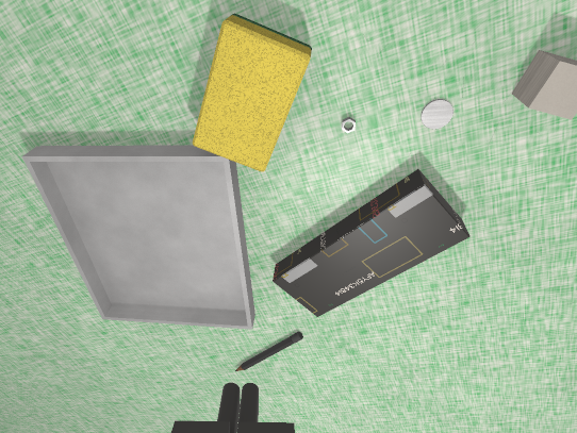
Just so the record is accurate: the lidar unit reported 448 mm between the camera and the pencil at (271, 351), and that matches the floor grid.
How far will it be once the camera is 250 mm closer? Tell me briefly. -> That comes to 198 mm.
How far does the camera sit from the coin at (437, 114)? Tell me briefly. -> The camera is separated from the coin at (437, 114) by 279 mm.
